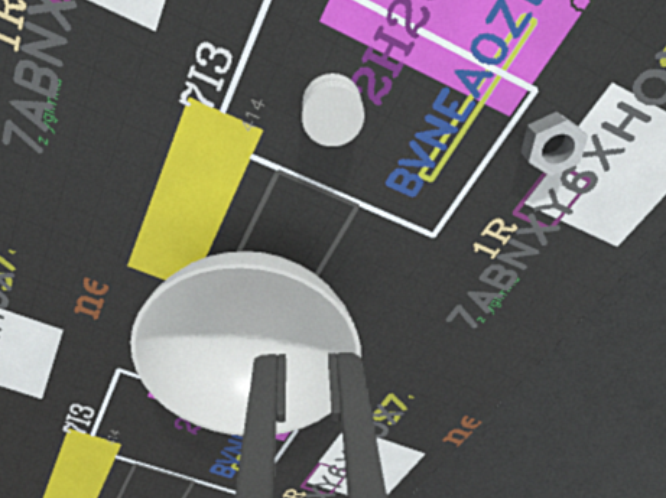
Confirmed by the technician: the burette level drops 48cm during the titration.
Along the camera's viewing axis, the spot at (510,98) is 36.3cm out.
